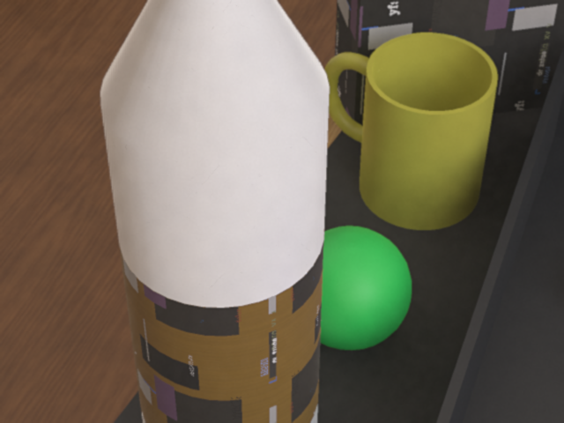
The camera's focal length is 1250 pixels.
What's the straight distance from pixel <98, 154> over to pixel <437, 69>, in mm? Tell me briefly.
Around 1324 mm.
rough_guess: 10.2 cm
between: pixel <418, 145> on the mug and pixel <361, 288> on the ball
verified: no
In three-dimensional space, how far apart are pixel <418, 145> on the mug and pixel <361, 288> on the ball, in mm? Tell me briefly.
roughly 106 mm
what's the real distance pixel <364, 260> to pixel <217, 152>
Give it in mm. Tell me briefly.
Around 213 mm.
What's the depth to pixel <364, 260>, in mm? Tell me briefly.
Somewhere near 645 mm.
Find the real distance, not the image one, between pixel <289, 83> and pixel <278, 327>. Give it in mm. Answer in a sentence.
It comes to 118 mm.
